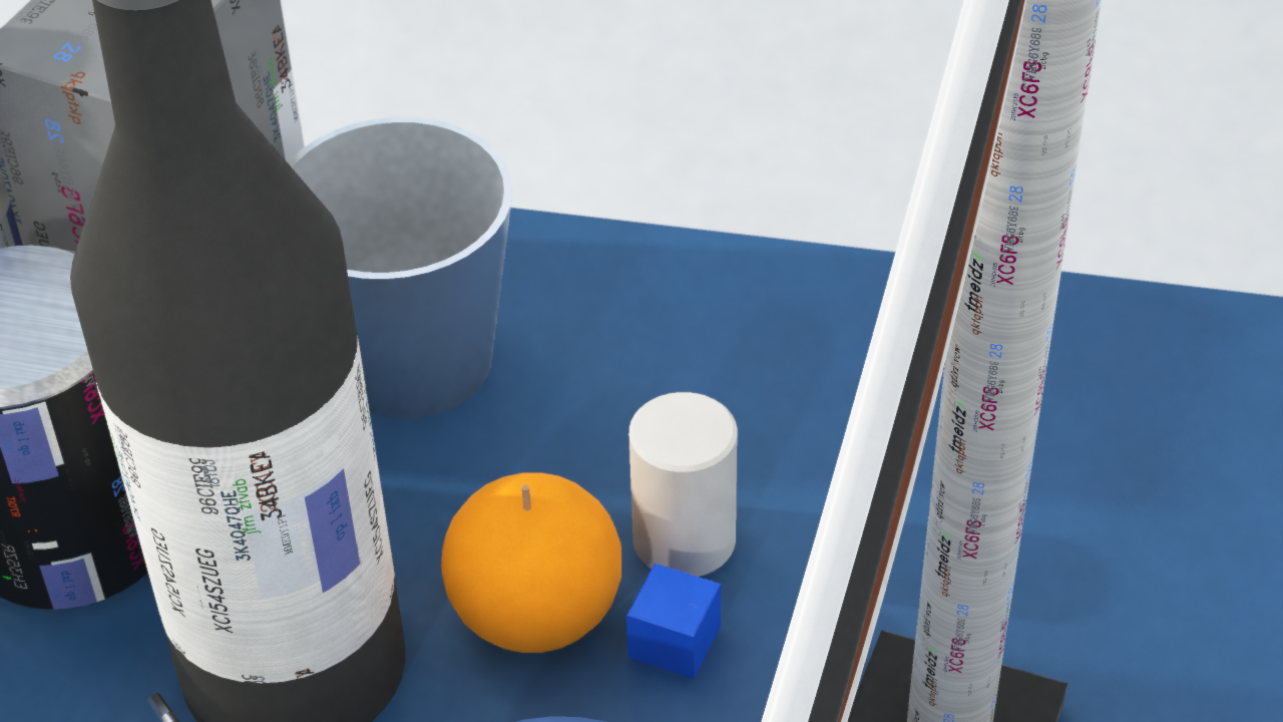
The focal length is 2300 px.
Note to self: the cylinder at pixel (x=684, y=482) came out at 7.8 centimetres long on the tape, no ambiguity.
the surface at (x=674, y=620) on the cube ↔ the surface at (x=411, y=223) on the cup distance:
25.2 centimetres
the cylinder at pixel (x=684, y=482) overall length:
7.8 centimetres
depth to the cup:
107.5 centimetres
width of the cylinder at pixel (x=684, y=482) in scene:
4.4 centimetres
